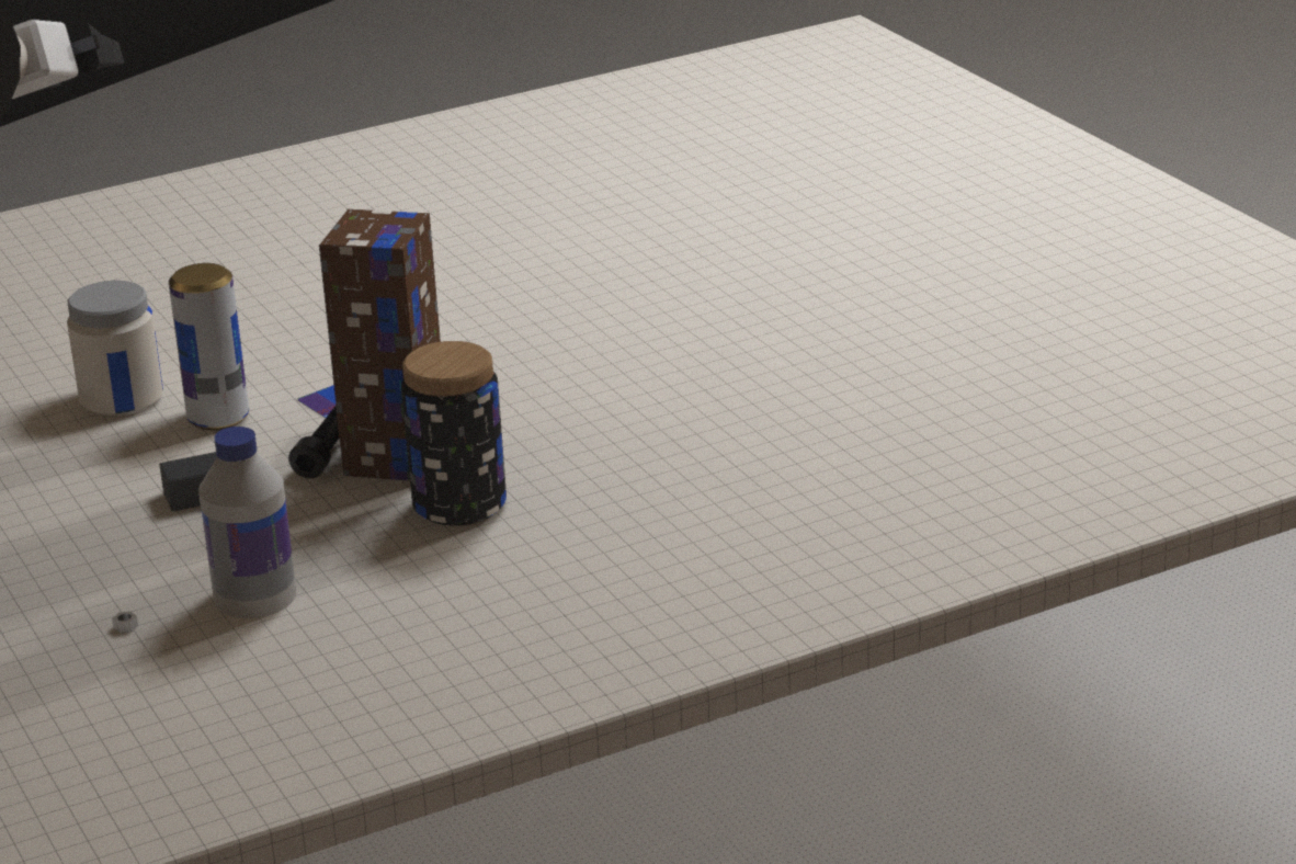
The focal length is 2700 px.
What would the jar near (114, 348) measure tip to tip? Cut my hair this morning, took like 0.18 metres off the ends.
0.11 metres
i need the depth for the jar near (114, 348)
2.27 metres
